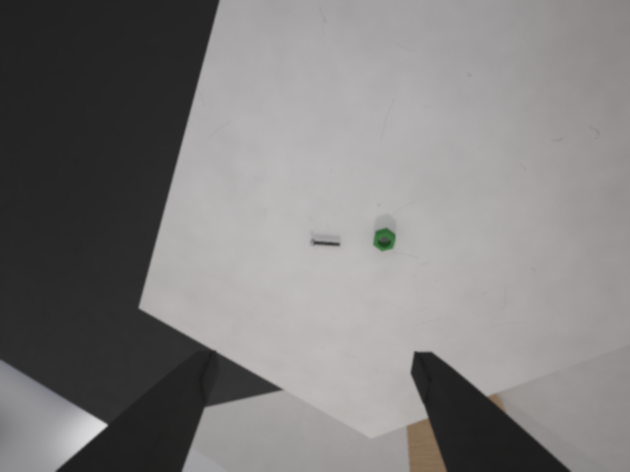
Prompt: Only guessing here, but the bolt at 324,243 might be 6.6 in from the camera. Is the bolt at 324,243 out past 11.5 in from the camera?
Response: Nope.

